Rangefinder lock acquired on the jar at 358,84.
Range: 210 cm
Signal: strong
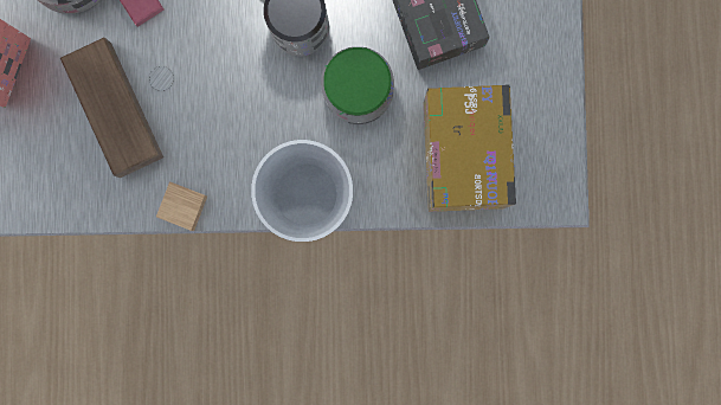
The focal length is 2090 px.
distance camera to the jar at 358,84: 210 cm
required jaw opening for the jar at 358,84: 7 cm
